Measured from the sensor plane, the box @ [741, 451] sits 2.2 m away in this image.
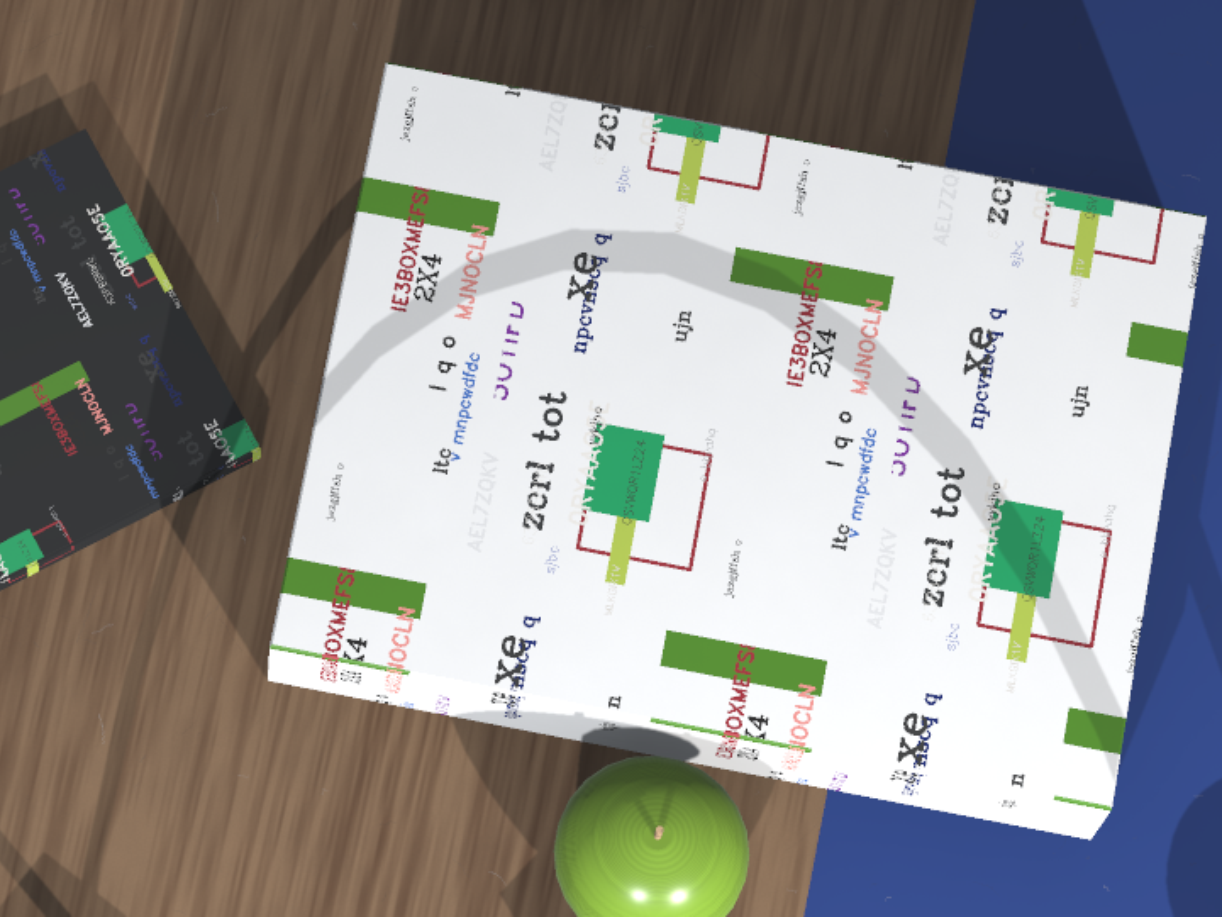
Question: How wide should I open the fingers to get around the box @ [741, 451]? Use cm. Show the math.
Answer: Depth = 220.0 cm (from the question)
Opposite edges: (326, 368), (1155, 529)
Span in the image = √((1155 − 326)² + (529 − 368)²) = 844 px
Focal length ≈ 6500 px
Real span = depth × span in the image / focal length = 220.0 × 844 / 6500 = 28.6 cm
